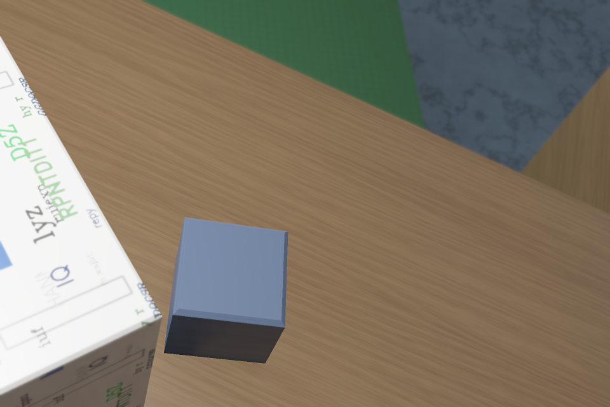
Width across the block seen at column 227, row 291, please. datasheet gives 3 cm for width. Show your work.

Actual span = 3.0 cm, as given
So the width is 3.0 cm.
